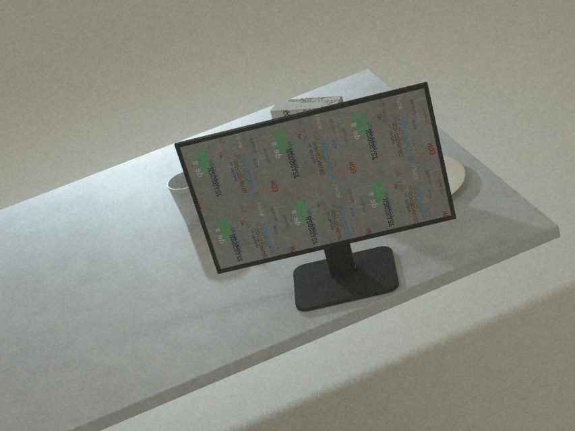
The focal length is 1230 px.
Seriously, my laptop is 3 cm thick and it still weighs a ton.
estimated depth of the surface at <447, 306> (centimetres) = 350
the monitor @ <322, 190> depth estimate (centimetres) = 250
